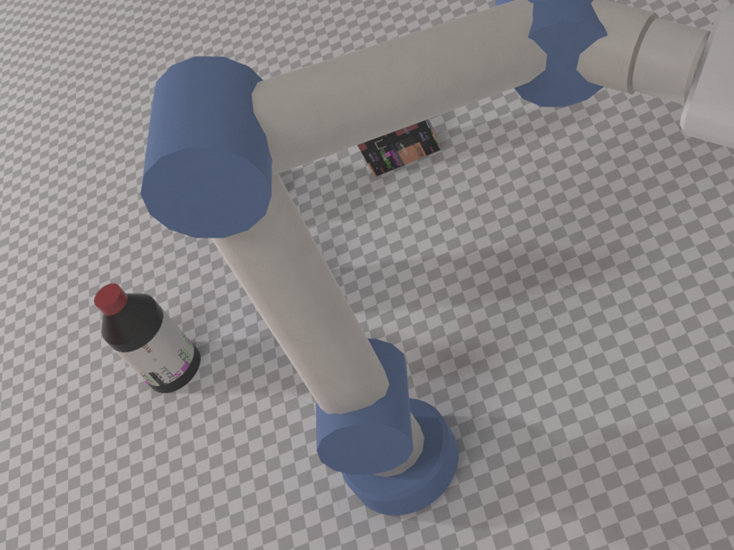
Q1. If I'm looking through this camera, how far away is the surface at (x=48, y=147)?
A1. roughly 153.6 cm

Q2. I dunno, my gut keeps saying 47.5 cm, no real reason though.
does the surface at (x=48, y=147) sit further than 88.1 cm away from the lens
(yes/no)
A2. yes

